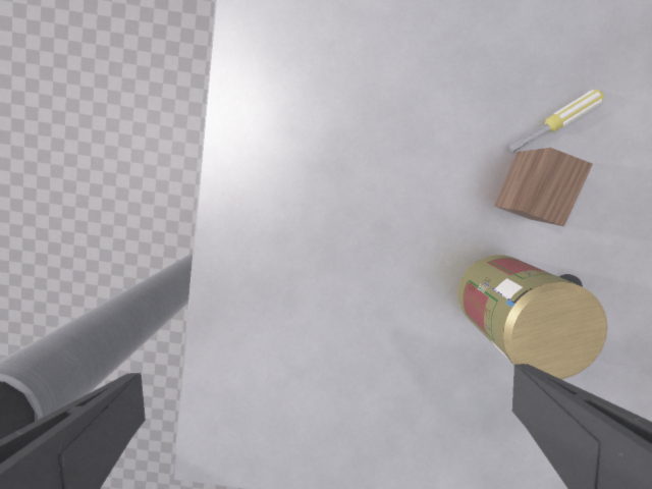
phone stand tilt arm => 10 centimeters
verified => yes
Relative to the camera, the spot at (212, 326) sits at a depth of 40 centimeters.
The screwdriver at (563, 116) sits 35 centimeters from the camera.
